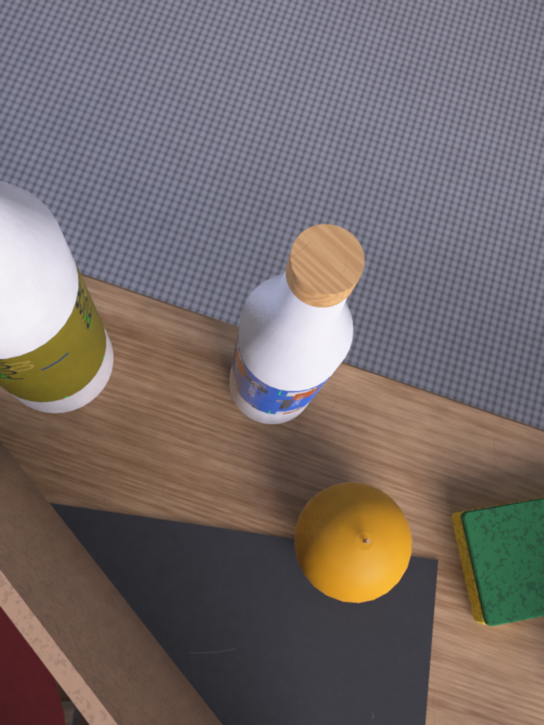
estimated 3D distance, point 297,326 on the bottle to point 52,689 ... 0.202 meters
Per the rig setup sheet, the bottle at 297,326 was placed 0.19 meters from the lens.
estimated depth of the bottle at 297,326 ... 0.19 meters
